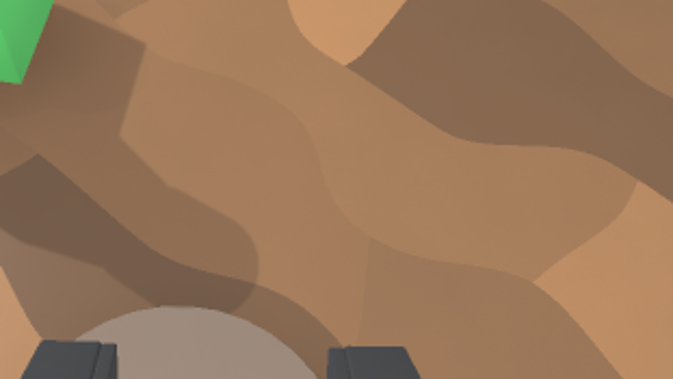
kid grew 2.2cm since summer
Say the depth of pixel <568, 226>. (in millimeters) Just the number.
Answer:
260
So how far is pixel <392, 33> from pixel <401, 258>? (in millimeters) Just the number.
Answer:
90
